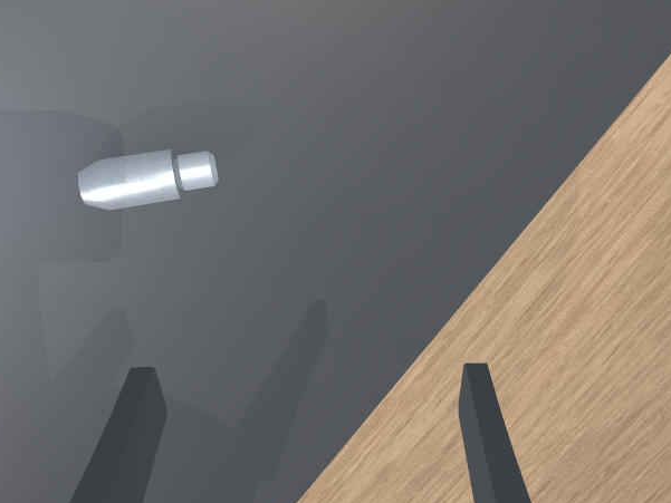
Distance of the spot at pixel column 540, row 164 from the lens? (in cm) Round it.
25
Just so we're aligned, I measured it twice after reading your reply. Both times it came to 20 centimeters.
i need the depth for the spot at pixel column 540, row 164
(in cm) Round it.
20
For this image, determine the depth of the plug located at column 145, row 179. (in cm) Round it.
16
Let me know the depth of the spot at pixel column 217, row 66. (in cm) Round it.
16
